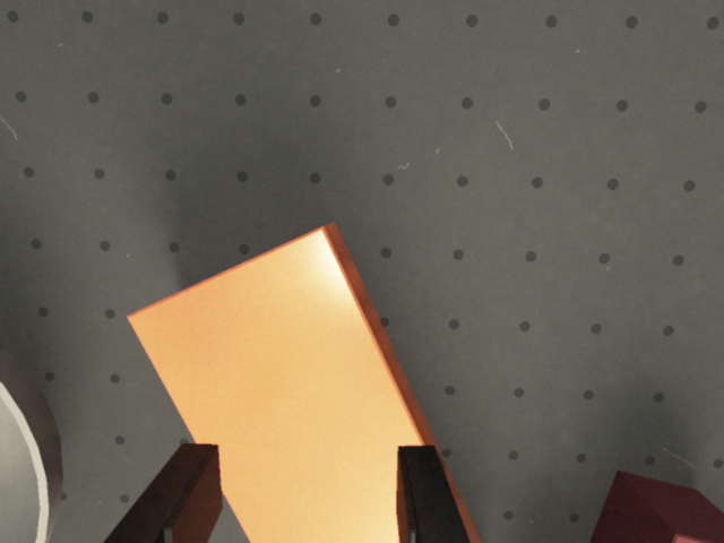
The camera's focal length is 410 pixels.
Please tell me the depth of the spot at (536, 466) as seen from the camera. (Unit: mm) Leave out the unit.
170
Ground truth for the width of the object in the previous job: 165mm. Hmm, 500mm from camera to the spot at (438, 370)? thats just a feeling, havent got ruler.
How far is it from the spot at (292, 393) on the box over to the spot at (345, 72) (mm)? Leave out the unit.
114
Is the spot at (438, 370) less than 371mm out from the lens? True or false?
True
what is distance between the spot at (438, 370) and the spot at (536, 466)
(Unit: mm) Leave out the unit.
59
